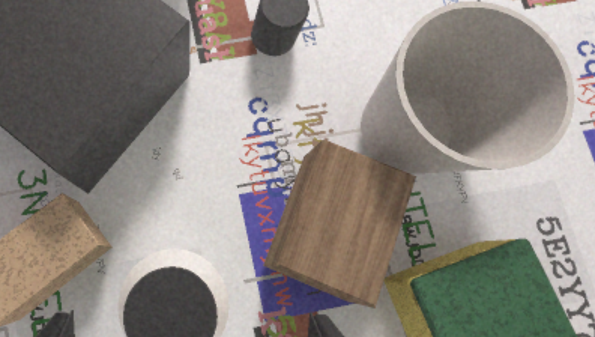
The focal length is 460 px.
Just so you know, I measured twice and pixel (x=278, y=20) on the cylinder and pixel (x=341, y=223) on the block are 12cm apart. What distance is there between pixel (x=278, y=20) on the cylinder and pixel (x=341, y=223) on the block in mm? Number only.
120

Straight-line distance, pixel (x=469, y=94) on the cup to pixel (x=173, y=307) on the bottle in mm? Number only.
222

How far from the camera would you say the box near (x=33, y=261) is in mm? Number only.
210

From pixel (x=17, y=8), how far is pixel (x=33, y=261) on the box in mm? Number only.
127

